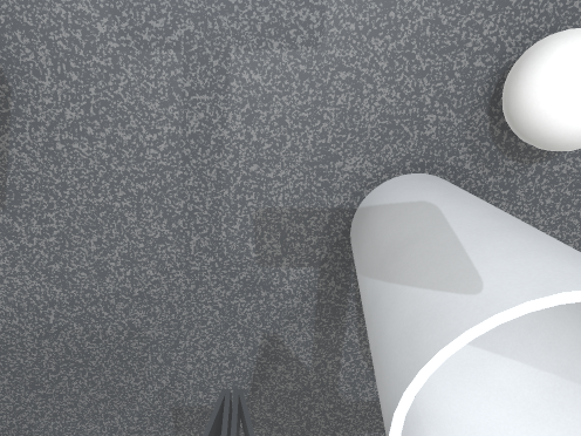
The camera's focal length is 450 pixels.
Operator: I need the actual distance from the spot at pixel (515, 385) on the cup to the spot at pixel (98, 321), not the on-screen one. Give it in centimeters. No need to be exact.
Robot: ~19 cm
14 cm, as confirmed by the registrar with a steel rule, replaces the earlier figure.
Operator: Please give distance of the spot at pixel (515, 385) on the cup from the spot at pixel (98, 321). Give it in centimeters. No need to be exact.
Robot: 14 cm
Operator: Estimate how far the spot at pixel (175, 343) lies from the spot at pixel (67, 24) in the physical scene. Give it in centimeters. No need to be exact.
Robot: ~11 cm
